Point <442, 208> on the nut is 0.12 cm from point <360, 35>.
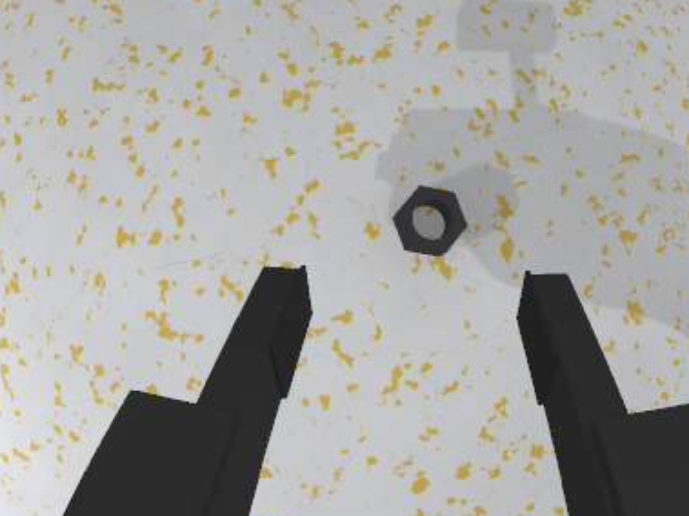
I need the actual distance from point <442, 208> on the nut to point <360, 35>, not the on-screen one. I think there's been a mix-up: it looks like 0.119 meters, not 0.12 cm.
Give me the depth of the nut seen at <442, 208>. 0.225 meters
